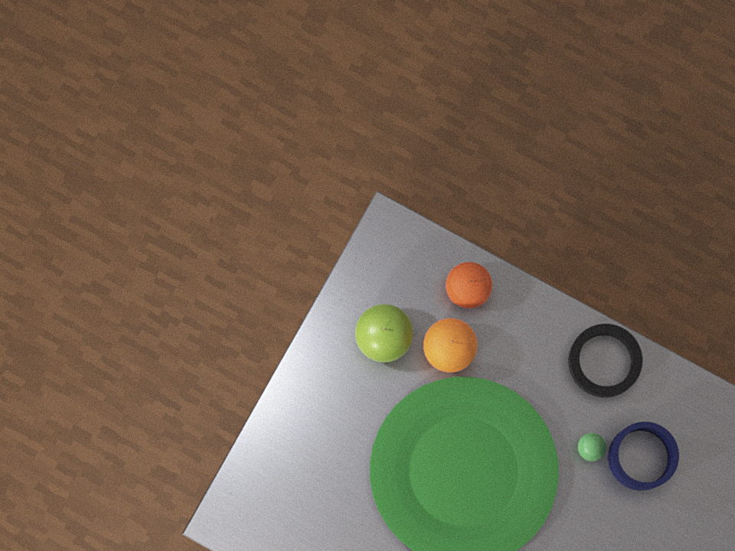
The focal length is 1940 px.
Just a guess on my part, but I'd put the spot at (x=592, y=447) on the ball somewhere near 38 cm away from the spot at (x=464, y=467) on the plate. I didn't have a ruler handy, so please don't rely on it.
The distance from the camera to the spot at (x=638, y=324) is 353 cm.
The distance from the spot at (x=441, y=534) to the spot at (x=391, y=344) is 28 cm.
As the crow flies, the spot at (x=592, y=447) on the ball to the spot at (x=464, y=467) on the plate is 18 cm.
